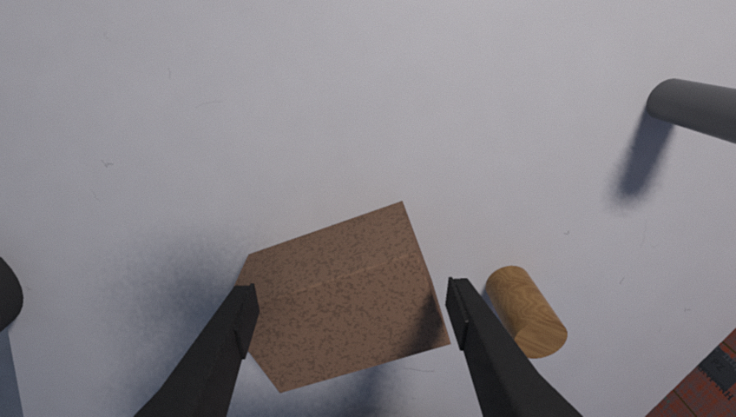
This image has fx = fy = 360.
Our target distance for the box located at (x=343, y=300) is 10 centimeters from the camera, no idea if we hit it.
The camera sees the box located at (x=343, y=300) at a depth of 17.5 centimeters.
